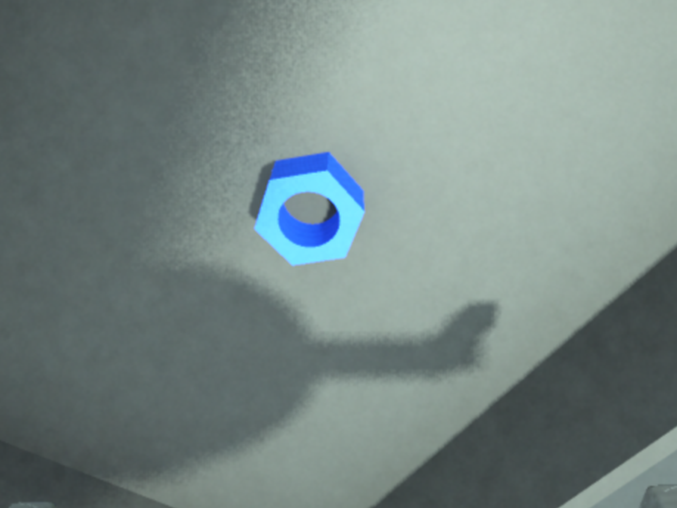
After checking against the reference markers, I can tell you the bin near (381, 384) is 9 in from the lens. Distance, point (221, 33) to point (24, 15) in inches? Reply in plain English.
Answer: Straight line: 2.2 in.
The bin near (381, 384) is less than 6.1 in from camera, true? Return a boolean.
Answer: false
